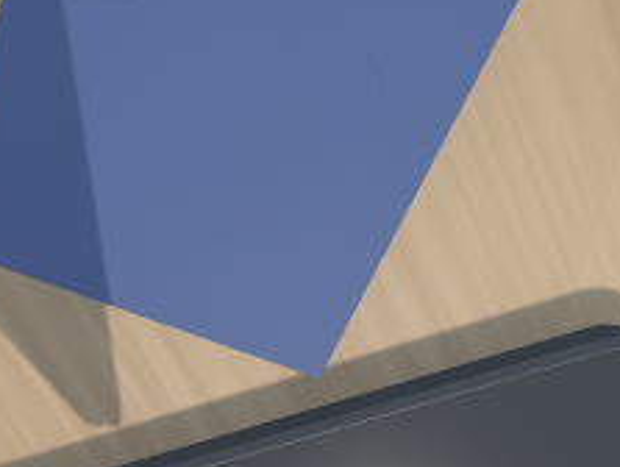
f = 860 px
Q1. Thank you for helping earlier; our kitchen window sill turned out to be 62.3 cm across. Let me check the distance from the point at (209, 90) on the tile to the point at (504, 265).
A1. About 6.4 cm, straight-line.

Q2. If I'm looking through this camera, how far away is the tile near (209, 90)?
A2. It's roughly 13.8 cm from the lens.

